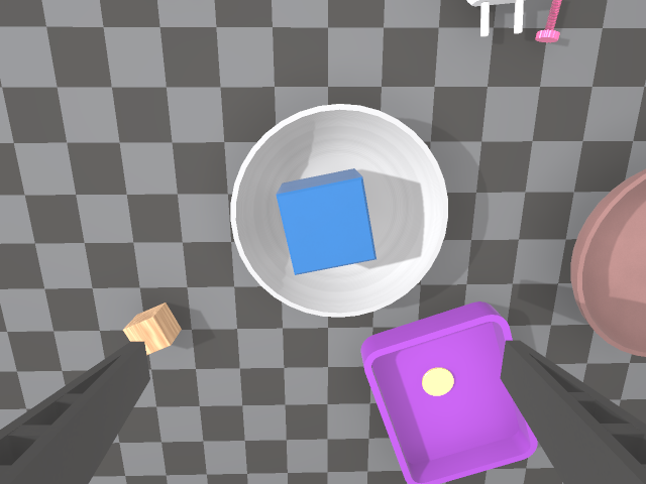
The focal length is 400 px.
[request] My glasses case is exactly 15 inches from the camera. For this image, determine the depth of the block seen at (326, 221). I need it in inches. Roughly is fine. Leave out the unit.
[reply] 8
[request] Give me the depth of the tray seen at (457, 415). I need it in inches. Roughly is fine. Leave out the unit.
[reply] 12
